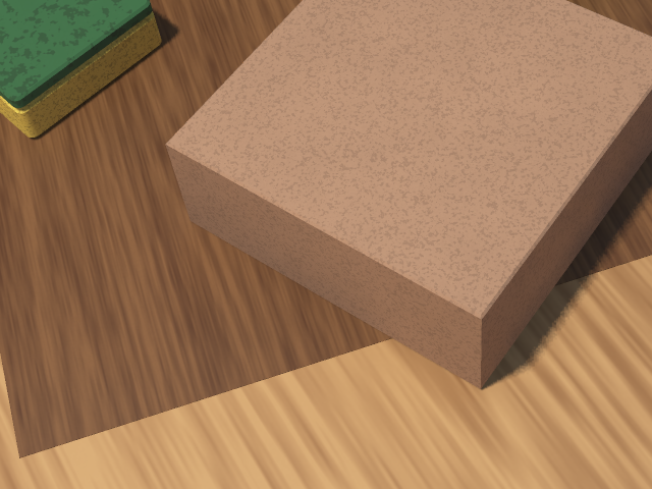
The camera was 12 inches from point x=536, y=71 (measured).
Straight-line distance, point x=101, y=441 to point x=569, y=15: 6 inches.
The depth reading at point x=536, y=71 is 12 inches.
